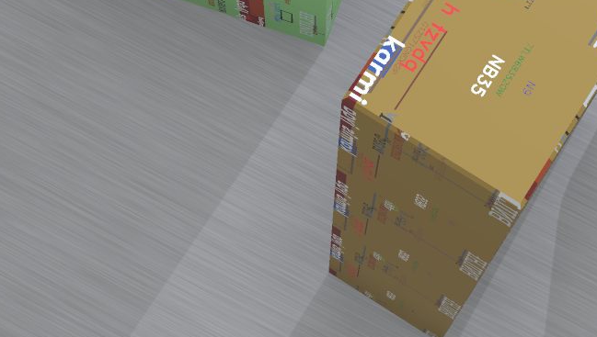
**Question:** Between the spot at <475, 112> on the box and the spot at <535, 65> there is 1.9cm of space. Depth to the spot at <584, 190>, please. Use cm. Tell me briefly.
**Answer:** The z-distance from the camera to the spot at <584, 190> is 58.4cm.

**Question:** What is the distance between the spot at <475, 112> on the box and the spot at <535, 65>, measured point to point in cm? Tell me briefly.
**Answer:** Between the spot at <475, 112> on the box and the spot at <535, 65>, the distance is 1.9cm.

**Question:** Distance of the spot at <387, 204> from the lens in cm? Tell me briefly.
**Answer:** The camera sees the spot at <387, 204> at a depth of 42.4cm.

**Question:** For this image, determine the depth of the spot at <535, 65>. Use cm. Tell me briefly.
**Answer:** The distance from the camera to the spot at <535, 65> is 36cm.

